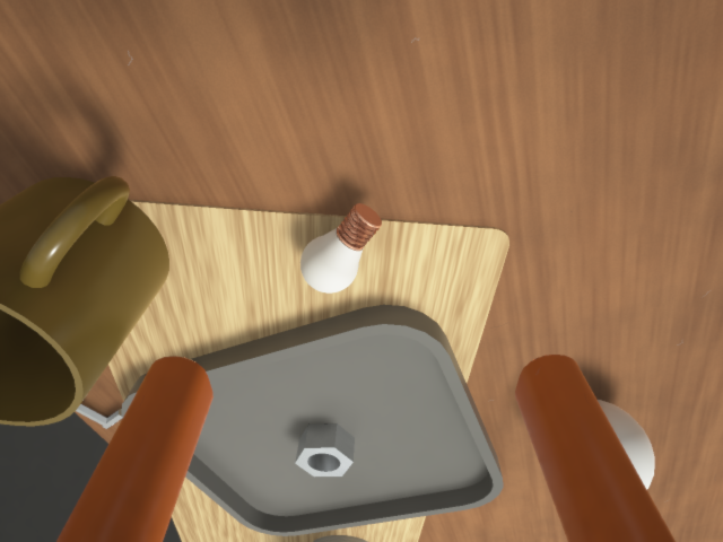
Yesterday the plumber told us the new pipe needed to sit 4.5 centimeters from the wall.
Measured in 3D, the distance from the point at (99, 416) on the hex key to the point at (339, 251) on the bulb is 25.9 centimeters.
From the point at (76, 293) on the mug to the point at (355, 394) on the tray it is 18.8 centimeters.
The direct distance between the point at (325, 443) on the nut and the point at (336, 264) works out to 16.5 centimeters.
